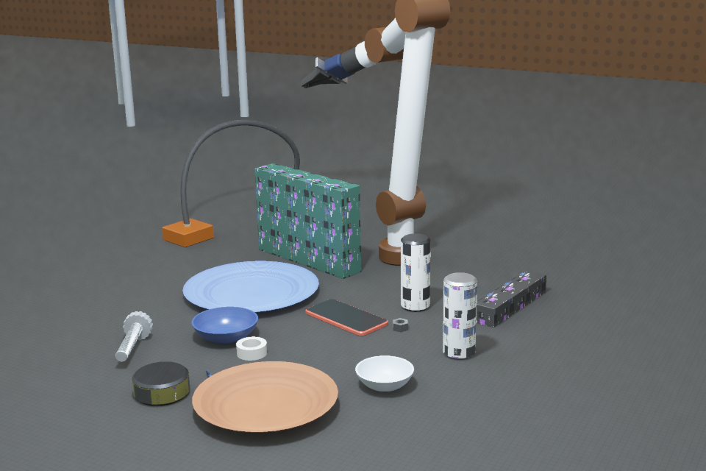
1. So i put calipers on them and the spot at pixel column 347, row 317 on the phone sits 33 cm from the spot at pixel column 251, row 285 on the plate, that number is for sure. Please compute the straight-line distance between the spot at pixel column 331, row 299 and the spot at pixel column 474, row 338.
About 44 cm.
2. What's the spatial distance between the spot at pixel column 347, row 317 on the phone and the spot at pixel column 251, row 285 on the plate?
33 cm.
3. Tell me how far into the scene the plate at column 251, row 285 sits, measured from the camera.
About 251 cm.
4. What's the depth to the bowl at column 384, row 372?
About 203 cm.
